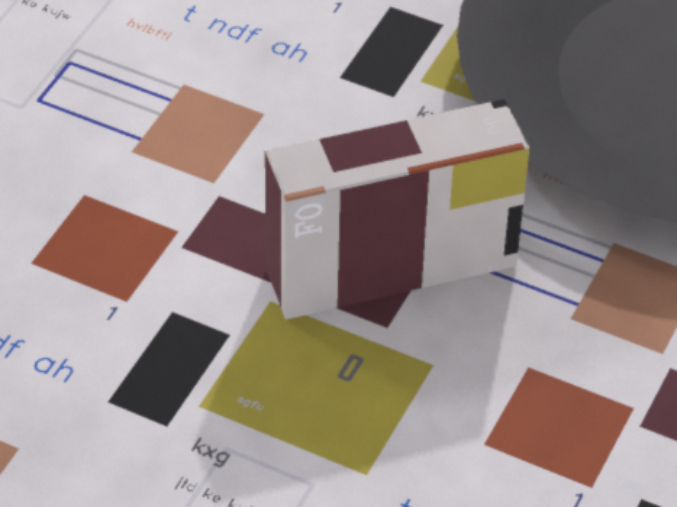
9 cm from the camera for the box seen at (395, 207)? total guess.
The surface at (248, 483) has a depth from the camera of 82 cm.
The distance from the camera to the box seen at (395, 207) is 84 cm.
